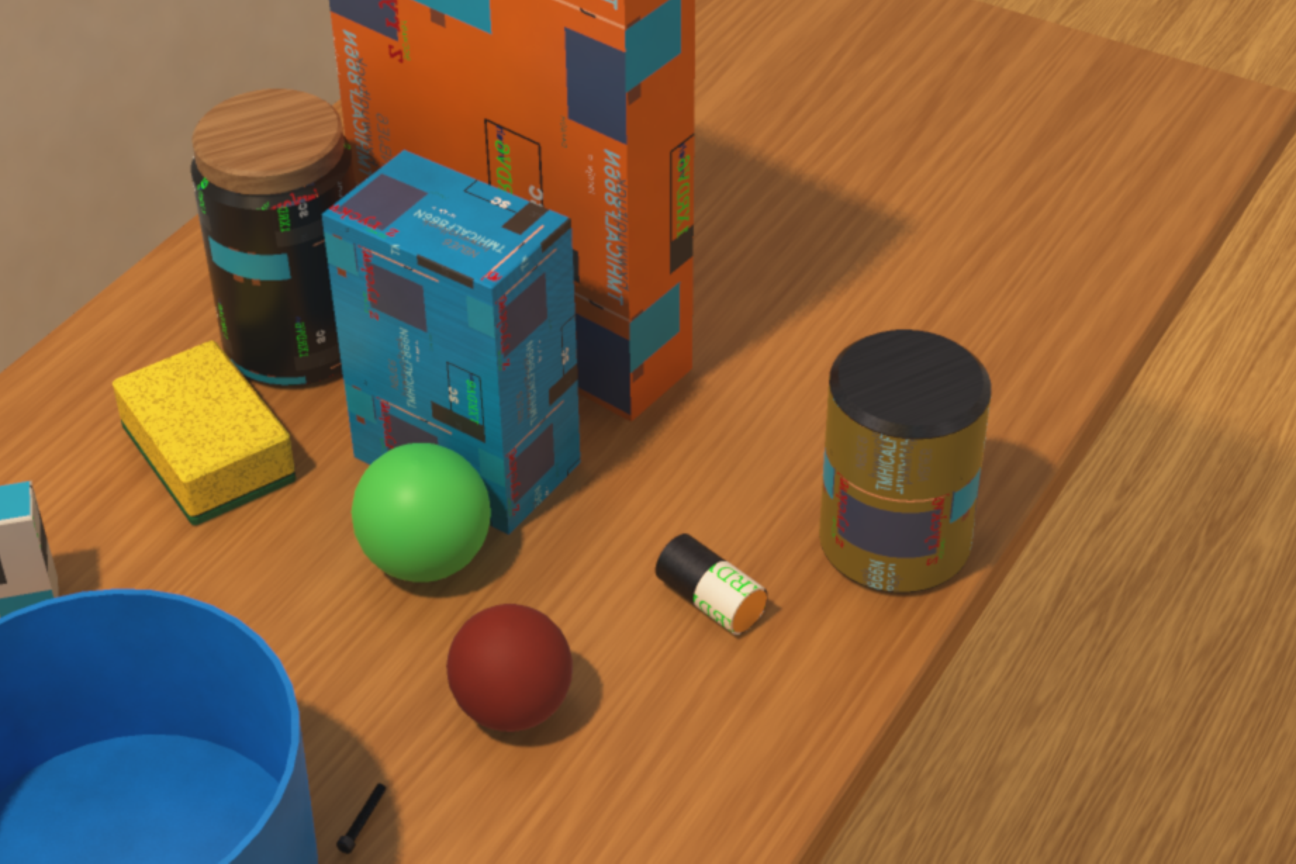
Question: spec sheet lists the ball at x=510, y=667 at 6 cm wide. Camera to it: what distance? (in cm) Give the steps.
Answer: Real span = 6.0 cm (your figure)
Edges: (446, 667), (572, 667)
Span in pixels = 572 − 446 = 126 px
Focal length ≈ 2130 px
Distance = focal length × real span ÷ span in pixels = 2130 × 6.0 ÷ 126 = 101.4 cm
